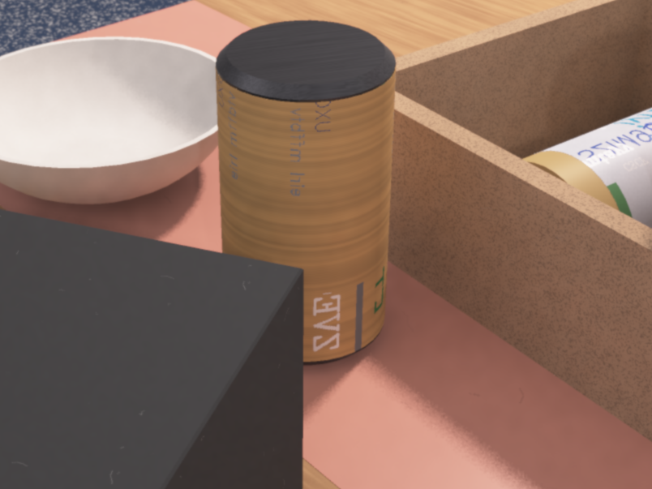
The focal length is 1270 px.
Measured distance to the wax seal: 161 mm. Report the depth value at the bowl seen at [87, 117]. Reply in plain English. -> Maybe 667 mm.
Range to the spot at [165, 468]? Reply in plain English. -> Maybe 316 mm.
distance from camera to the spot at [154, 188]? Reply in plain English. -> Maybe 587 mm.
